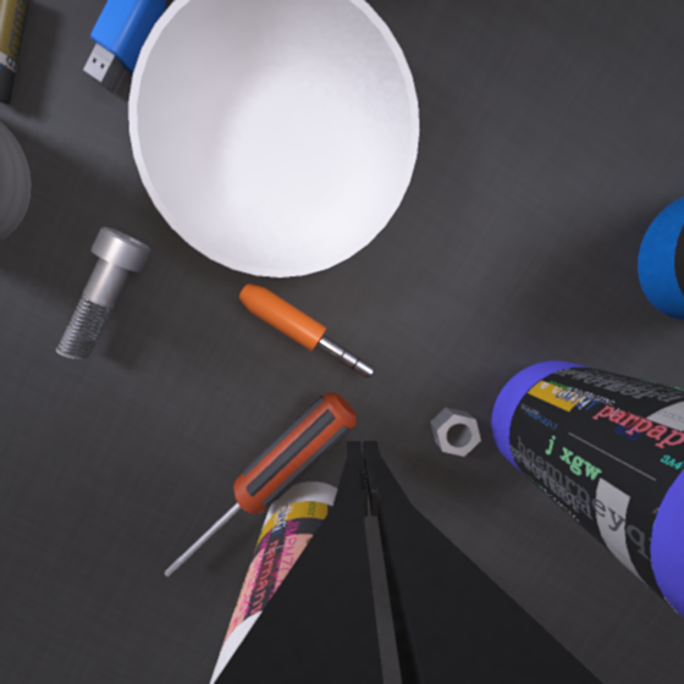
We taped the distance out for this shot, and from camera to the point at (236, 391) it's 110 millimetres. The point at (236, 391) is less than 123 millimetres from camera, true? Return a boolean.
true
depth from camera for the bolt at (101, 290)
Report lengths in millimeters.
roughly 94 millimetres
